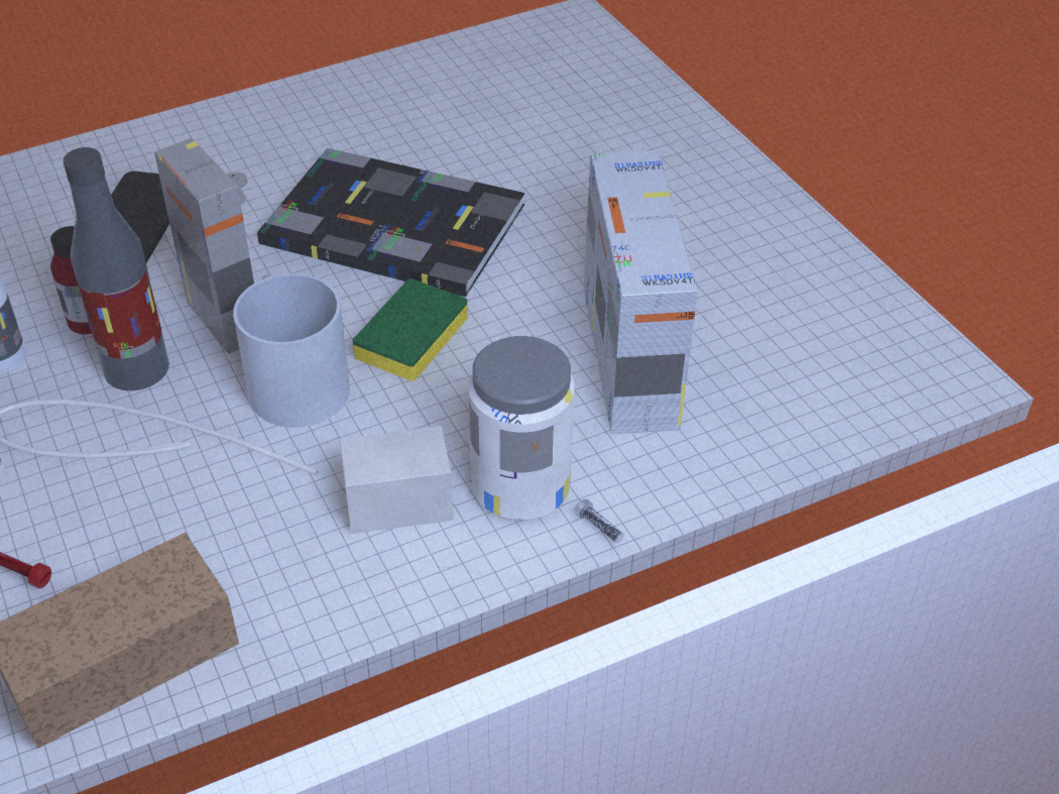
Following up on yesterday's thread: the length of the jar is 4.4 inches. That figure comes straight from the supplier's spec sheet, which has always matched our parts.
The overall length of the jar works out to 4.4 inches.
